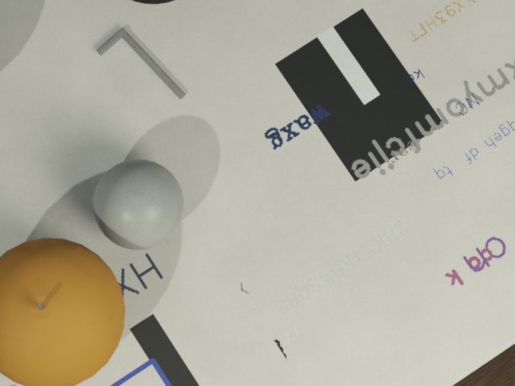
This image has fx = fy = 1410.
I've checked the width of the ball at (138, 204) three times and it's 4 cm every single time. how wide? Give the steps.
Real size ≈ 4.0 cm (given)
There's nothing to calculate: the width is 4.0 cm.
